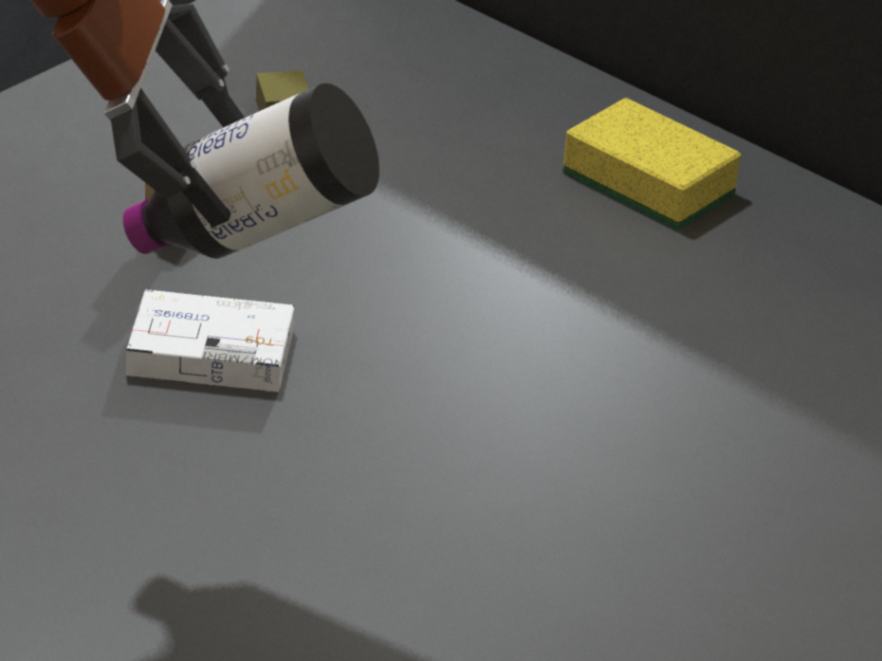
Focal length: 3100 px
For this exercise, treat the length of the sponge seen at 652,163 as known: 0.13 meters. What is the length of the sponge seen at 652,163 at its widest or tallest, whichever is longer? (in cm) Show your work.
True span = 13.0 cm (your figure)
Answer: 13.0 cm
